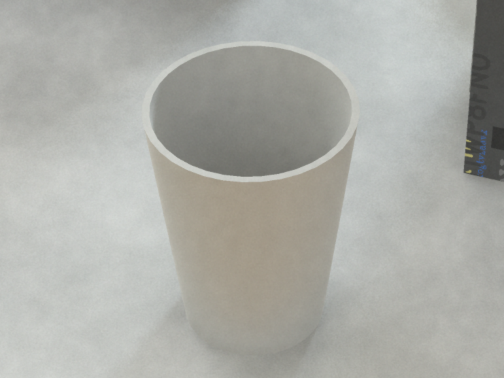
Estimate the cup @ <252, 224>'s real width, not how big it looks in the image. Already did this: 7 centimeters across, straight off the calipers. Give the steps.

Physical size ≈ 7.0 cm (given)
There's nothing to calculate: the width is 7.0 cm.
